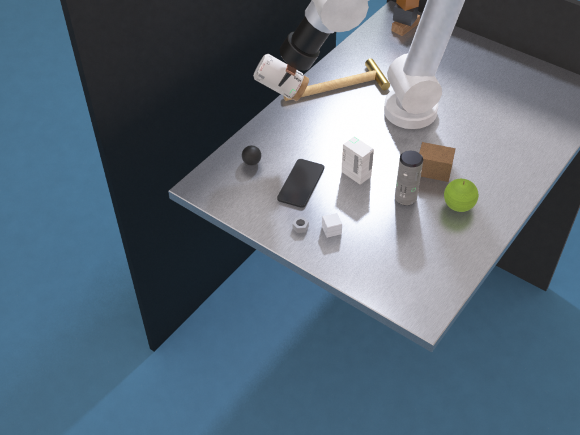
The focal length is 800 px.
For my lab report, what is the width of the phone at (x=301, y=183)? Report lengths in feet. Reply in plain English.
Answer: The phone at (x=301, y=183) measures 0.2 feet across.
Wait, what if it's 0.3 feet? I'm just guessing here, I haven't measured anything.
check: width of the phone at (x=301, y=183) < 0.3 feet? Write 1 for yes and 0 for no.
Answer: 1
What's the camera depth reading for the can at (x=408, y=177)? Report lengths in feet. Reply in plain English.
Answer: The range from the camera to the can at (x=408, y=177) is 5.9 feet.
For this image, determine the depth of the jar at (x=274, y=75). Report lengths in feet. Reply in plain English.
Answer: Measured from the camera, the jar at (x=274, y=75) is 6.1 feet away.
